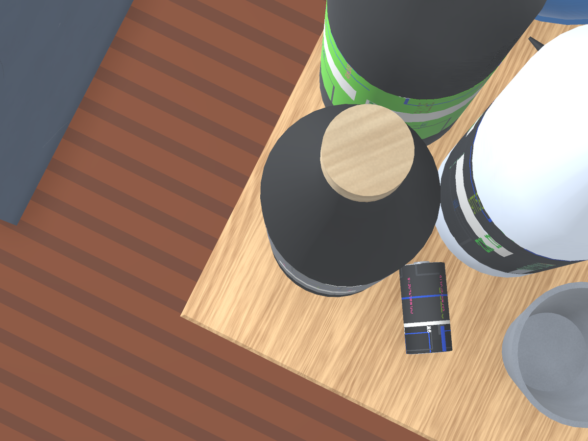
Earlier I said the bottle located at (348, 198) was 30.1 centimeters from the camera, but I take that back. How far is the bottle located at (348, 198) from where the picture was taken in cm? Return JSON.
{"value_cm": 38.9}

